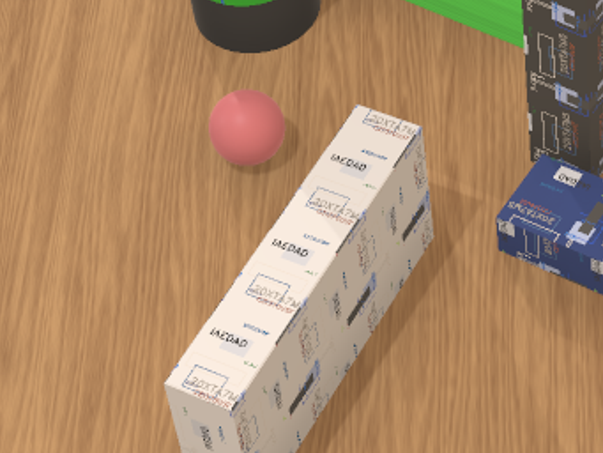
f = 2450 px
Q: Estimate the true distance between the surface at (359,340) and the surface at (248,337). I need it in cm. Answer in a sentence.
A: I'd say 11.1 cm.
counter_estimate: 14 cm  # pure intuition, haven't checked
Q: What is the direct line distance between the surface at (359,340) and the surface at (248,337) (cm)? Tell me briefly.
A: Just about 11.1 cm.
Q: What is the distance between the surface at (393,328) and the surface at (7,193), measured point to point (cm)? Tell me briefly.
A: Estimated: 24.2 cm.
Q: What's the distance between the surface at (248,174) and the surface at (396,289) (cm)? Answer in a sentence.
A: The distance is about 12.2 cm.
